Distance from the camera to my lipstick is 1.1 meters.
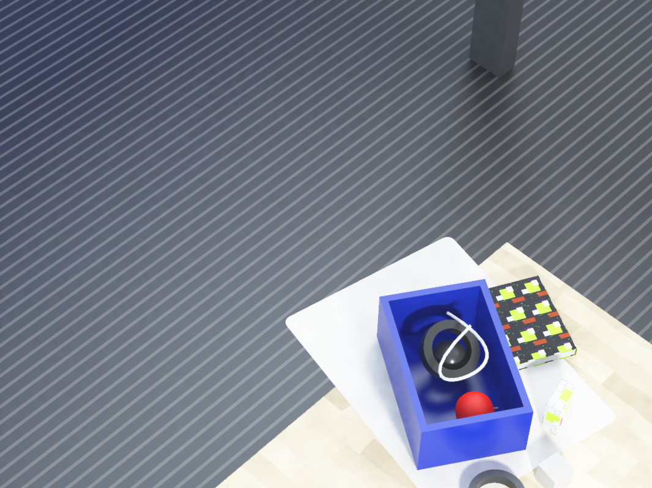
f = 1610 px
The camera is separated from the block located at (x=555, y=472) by 2.8 meters.
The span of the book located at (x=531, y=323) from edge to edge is 0.1 meters.
